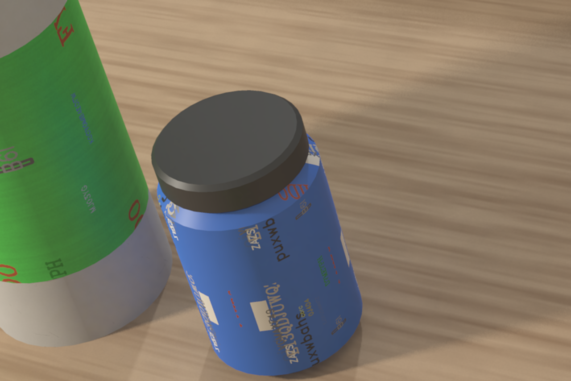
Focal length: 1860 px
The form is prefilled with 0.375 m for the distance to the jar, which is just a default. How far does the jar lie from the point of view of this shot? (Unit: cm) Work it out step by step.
Real size ~ 12.1 cm
Opposite edges: (209, 97), (309, 367)
Apparent size = sqrt((309 - 209)**2 + (367 - 97)**2) = 288 px
Depth = focal length * real size / apparent size = 1860 * 12.1 / 288 = 78.1 cm
